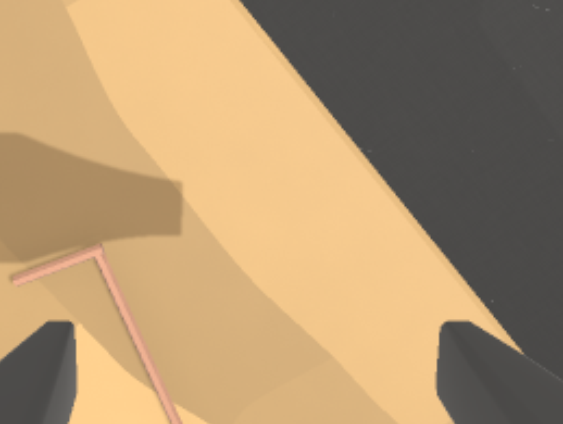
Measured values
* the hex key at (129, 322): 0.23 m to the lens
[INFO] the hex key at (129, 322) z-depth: 0.23 m
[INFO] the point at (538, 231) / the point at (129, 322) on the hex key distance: 1 m
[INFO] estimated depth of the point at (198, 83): 0.21 m
